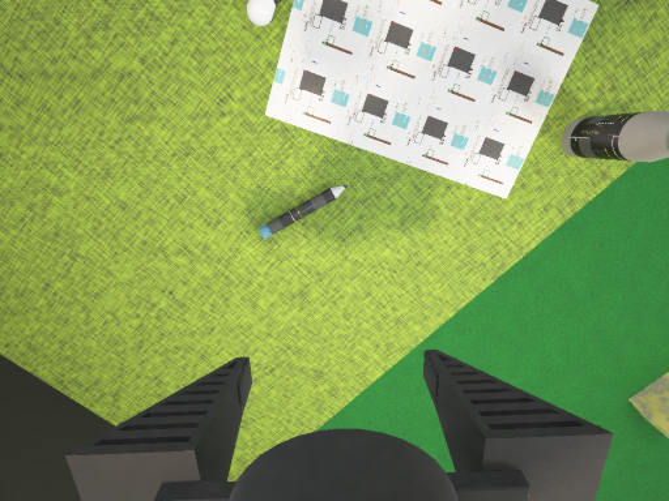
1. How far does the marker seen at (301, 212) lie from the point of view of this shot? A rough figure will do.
Roughly 39cm.
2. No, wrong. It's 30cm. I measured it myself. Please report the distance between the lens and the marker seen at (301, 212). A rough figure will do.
30cm.
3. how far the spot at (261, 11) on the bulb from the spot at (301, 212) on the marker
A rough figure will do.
Roughly 15cm.
